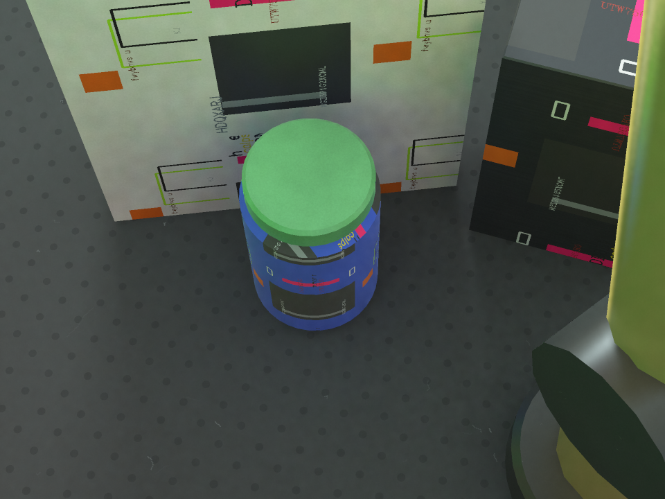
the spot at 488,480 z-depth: 63.2 cm
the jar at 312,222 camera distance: 56.3 cm
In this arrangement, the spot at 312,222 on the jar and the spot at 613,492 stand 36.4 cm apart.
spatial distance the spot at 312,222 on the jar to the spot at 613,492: 36.4 cm
